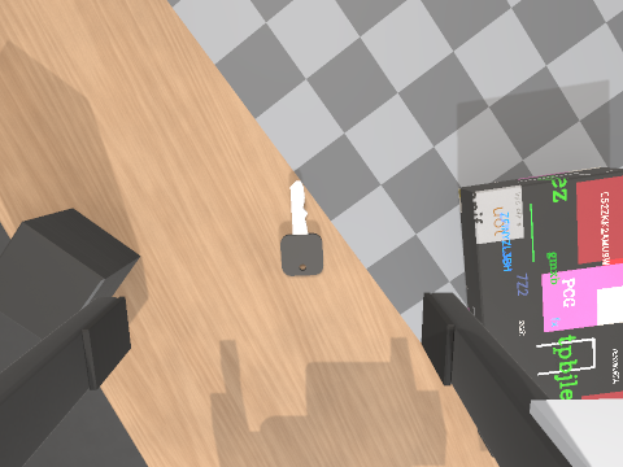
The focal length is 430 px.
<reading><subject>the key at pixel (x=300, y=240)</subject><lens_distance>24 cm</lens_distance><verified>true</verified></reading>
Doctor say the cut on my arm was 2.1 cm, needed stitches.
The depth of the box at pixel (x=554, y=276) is 22.4 cm.
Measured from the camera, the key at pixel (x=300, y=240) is 24 cm away.
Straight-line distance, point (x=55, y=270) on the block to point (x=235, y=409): 13.3 cm.
